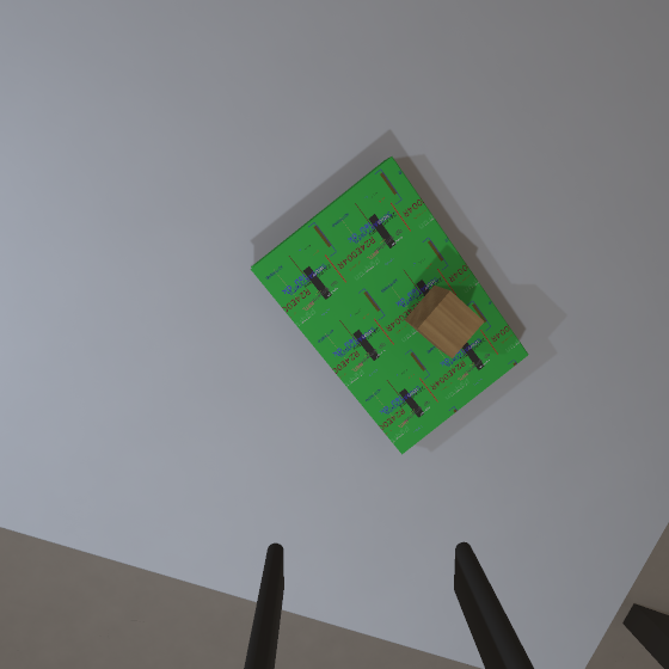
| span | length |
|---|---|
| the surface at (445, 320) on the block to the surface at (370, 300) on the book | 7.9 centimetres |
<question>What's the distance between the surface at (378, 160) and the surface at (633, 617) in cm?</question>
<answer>198.4 cm</answer>
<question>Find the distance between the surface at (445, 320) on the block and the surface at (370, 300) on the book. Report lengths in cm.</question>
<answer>7.9 cm</answer>
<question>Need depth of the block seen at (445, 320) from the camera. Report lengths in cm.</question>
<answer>50.1 cm</answer>
